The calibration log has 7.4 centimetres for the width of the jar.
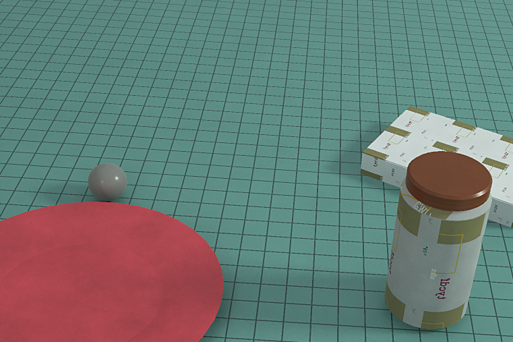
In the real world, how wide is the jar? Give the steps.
Real size ~ 7.4 cm (as stated)
No estimate is needed, so the answer is 7.4 cm.
